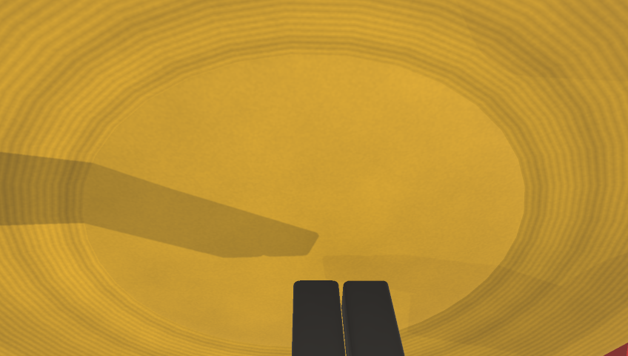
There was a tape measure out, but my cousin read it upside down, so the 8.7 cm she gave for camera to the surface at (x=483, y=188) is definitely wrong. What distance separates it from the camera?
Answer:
9.7 cm
